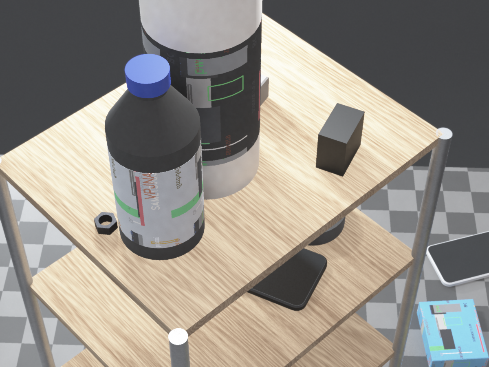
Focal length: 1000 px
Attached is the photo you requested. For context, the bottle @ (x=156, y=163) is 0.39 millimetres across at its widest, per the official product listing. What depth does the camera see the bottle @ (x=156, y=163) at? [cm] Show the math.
0.39 millimetres can't be right, so I'll go by the picture.
Real size: about 6.5 cm
Edges: (109, 159), (201, 154)
Size in pixels = sqrt((201 - 109)^2 + (159 - 154)^2) = 92 px
Depth = focal length * real size / size in pixels = 1000 * 6.5 / 92 = 70.7 cm
